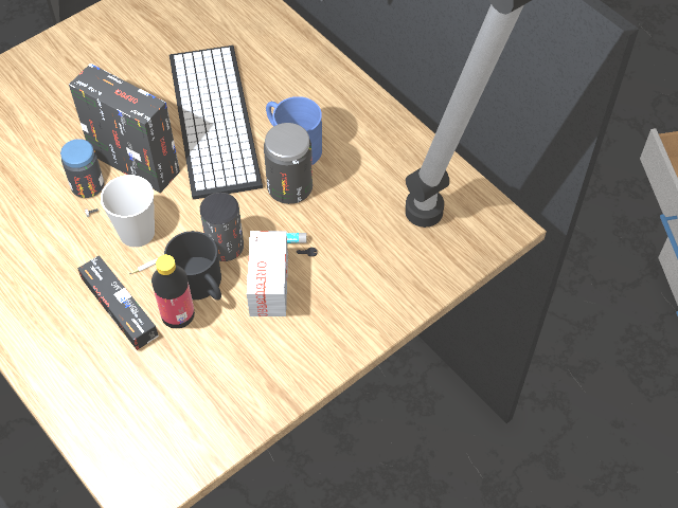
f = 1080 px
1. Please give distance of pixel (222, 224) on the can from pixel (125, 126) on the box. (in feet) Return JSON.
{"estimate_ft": 0.8}
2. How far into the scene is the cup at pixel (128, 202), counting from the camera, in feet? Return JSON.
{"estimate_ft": 6.2}
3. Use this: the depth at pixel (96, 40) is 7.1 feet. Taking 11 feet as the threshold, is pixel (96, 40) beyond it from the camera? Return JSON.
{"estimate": false}
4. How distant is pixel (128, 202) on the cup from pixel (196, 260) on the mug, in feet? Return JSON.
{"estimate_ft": 0.5}
